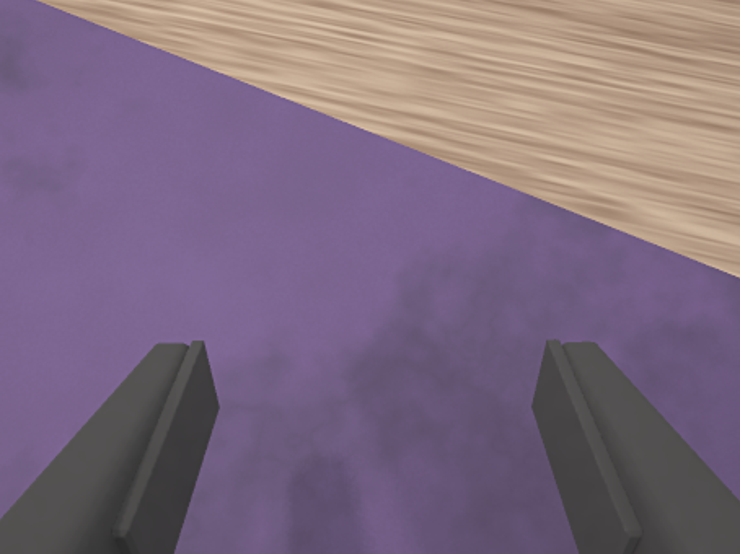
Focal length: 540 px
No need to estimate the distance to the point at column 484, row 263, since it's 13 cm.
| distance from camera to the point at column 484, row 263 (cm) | 13 |
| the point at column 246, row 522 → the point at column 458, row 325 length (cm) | 6.3 |
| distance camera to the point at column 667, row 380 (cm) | 12 |
